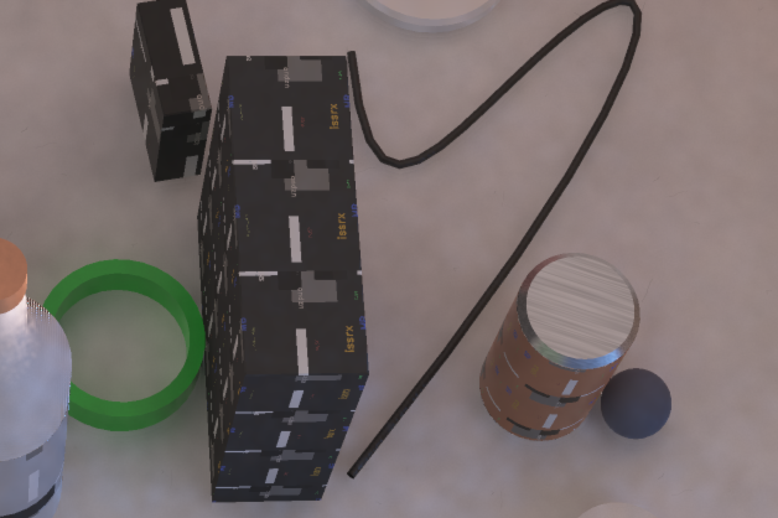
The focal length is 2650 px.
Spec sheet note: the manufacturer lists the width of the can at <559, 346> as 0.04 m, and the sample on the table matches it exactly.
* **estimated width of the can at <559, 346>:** 0.04 m
